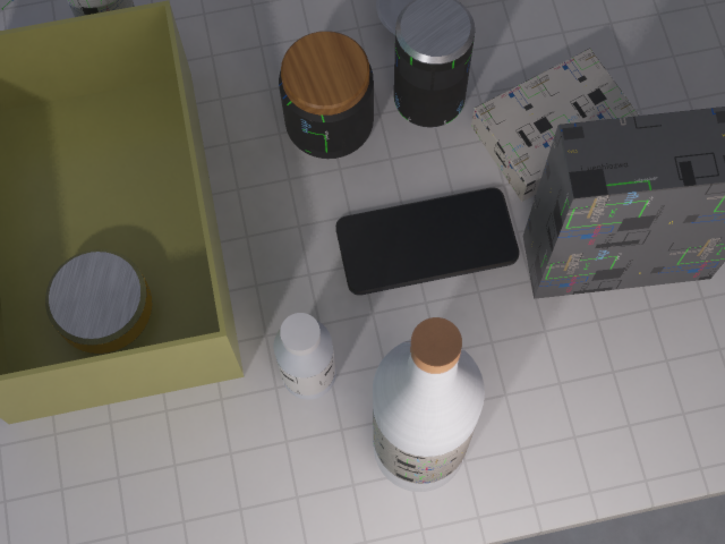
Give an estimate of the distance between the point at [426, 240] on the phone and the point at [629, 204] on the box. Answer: Close to 234 mm.
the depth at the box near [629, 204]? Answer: Approximately 814 mm.
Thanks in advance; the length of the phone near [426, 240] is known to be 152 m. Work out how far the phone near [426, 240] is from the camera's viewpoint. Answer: Close to 1006 mm.
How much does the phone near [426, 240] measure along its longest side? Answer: I think there's been a mix-up: it looks like 152 mm, not 152 m.
